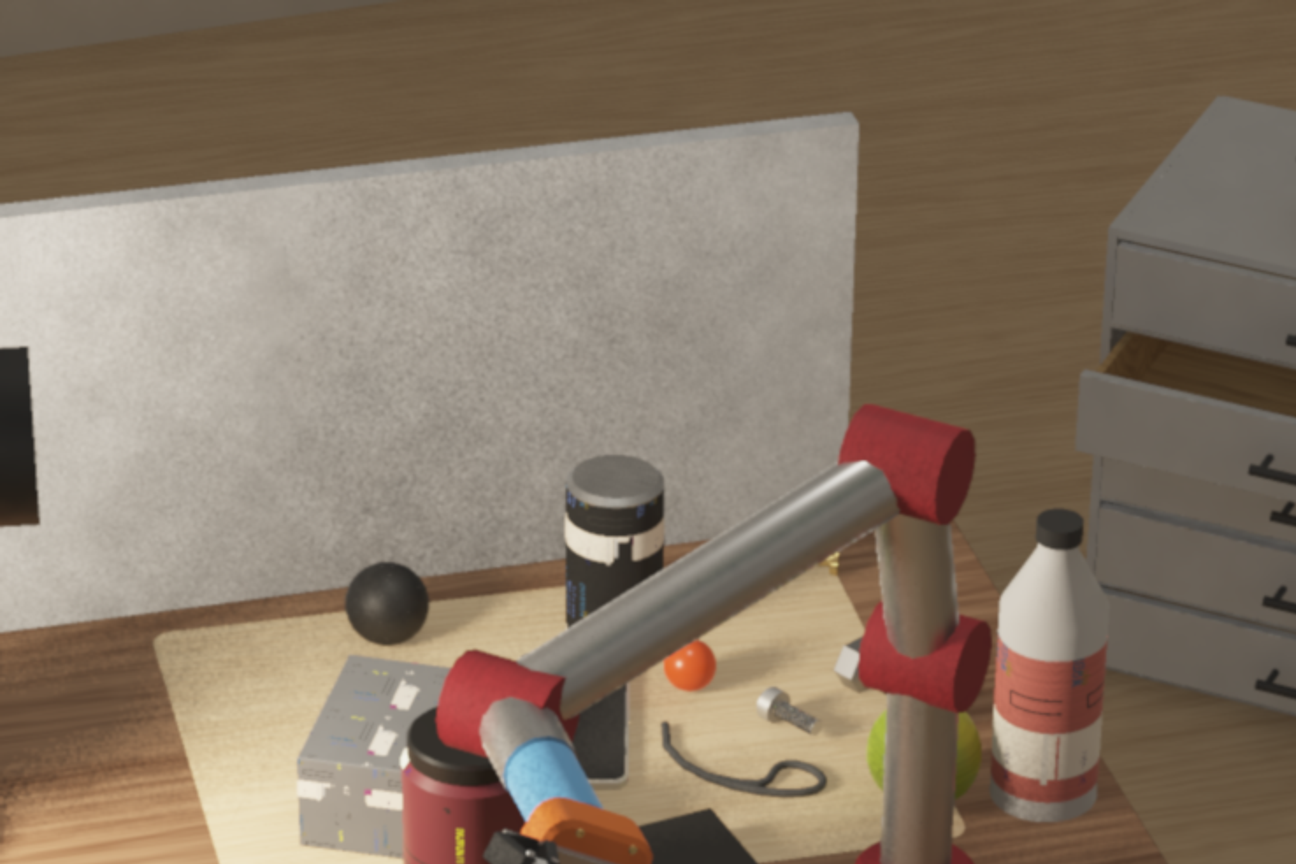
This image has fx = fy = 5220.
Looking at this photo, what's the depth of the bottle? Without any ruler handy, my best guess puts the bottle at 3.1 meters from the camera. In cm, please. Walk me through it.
Actual span: about 6.8 cm
Edges: (998, 662), (1105, 668)
Span in pixels = sqrt((1105 - 998)^2 + (668 - 662)^2) = 107 px
Depth = focal length * actual span / span in pixels = 5220 * 6.8 / 107 = 331.7 cm
